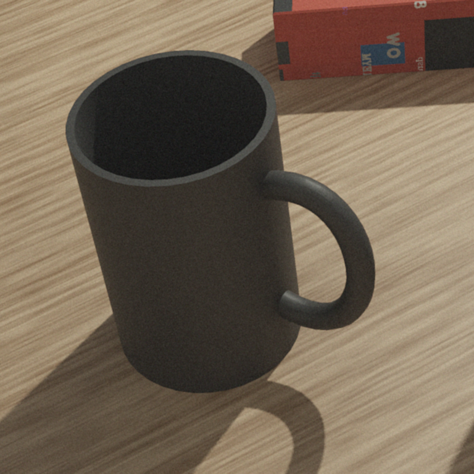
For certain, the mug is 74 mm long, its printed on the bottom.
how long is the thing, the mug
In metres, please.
0.074 m
